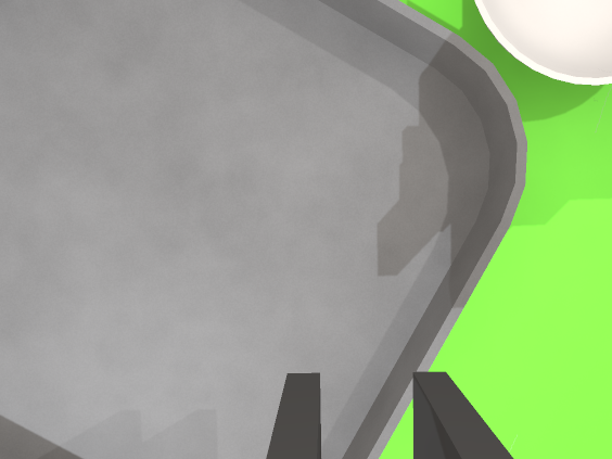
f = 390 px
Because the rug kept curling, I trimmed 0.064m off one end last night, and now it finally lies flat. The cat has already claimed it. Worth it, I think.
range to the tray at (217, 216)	0.183m
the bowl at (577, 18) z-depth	0.177m
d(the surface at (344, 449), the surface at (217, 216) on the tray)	0.127m
